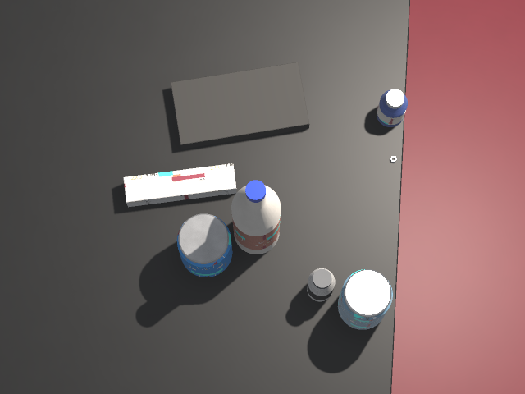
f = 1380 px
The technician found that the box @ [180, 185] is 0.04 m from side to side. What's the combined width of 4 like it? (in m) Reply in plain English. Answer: Going by the figure you gave, it's 0.16 m.
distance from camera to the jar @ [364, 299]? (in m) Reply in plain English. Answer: That's 1.74 m.
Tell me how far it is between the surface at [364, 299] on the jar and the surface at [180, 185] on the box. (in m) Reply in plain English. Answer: I get 0.31 m.
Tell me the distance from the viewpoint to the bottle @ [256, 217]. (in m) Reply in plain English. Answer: 1.7 m.
